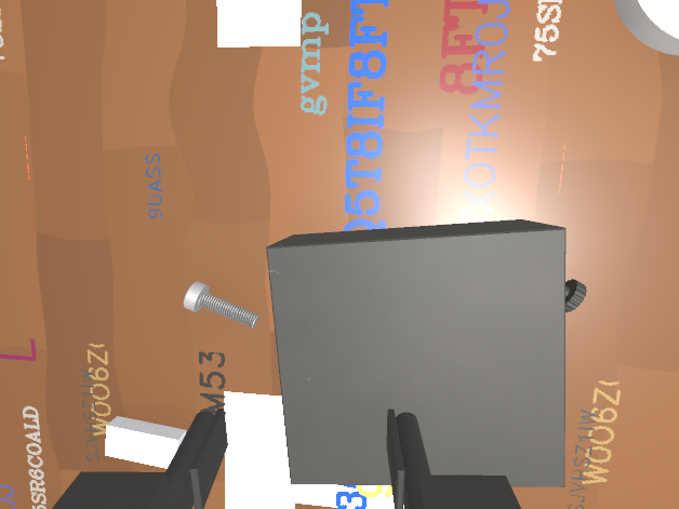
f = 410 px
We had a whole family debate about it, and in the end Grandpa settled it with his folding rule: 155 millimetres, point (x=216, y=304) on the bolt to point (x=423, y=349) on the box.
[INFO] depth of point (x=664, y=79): 260 millimetres
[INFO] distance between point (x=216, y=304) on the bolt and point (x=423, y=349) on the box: 155 millimetres
